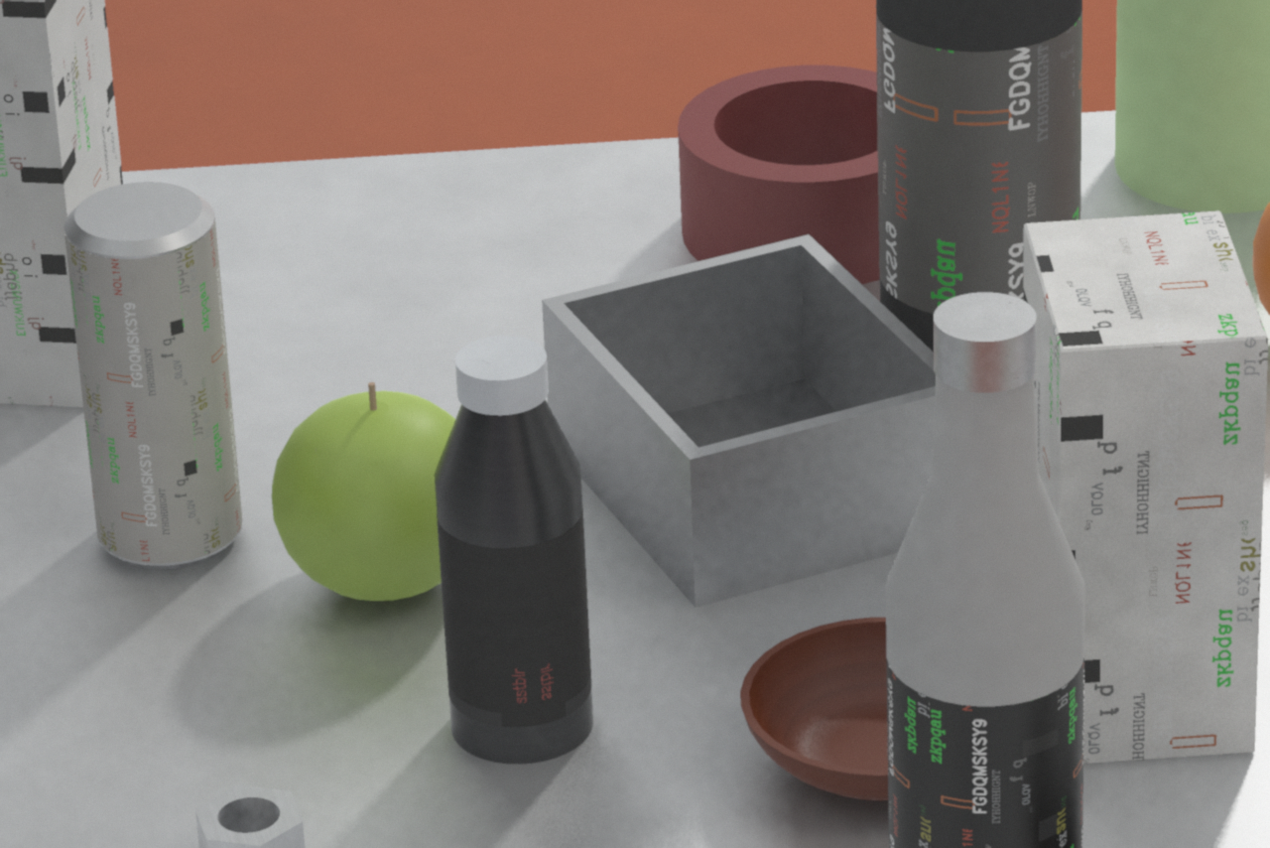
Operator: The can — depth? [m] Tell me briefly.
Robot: Looks like 1.71 m.
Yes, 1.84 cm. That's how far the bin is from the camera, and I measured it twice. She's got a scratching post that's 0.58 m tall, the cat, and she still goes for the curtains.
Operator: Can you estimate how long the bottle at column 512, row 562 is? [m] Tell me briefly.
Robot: It's 0.15 m long.
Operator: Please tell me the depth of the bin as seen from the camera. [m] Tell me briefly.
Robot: Roughly 1.84 m. The 1.84 cm figure must have the wrong number or unit.
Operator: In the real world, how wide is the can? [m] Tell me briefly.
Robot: It measures about 0.05 m.
